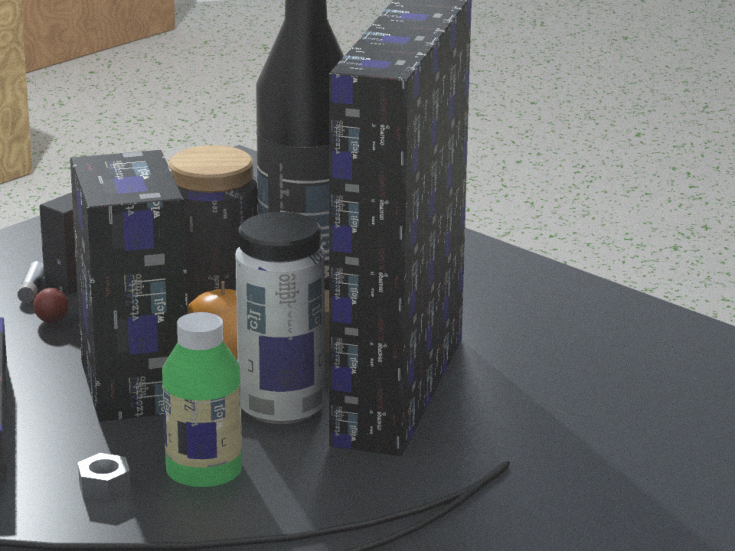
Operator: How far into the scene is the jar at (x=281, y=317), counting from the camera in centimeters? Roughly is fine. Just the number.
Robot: 143
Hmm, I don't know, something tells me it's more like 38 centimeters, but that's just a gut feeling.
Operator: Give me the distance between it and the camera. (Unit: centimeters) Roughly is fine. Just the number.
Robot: 143
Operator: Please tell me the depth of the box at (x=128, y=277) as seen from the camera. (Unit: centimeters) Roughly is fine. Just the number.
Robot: 143
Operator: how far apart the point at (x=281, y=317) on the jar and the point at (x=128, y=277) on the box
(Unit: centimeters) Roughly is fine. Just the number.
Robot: 11
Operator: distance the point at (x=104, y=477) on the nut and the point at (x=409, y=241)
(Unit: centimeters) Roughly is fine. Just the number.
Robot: 25
